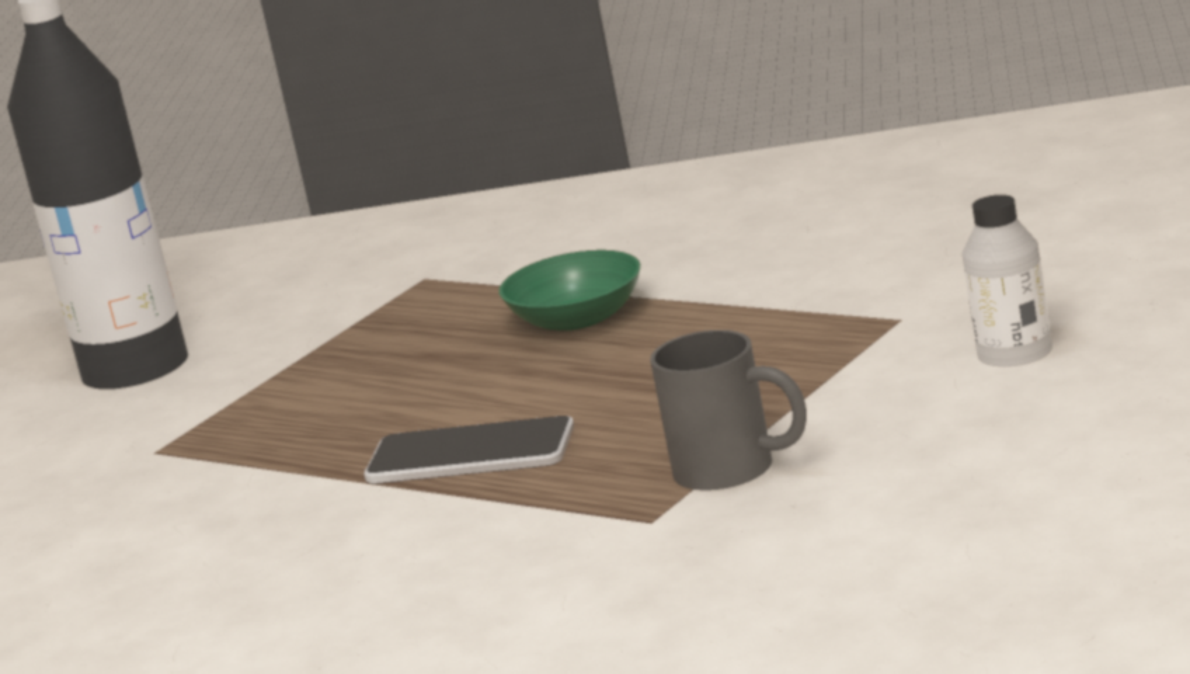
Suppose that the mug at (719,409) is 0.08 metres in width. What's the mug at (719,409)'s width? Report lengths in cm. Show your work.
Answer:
Real size ≈ 8.0 cm (as stated)
There's nothing to calculate: the width is 8.0 cm.
